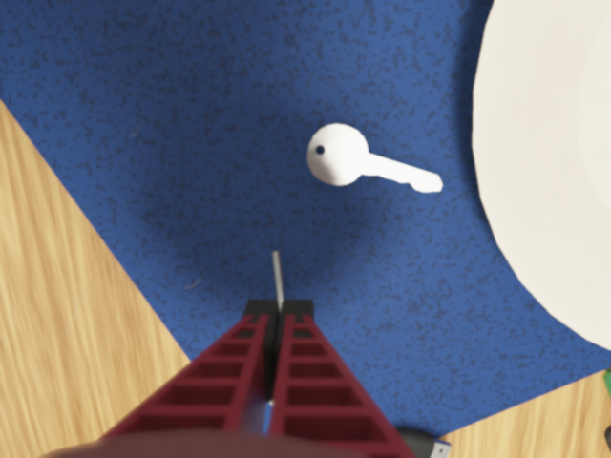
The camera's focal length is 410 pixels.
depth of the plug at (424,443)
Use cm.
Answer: 19.6
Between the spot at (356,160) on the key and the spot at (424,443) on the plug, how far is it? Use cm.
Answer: 13.7
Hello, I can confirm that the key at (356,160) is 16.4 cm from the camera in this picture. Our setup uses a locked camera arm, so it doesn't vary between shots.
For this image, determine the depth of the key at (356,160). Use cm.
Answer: 16.4
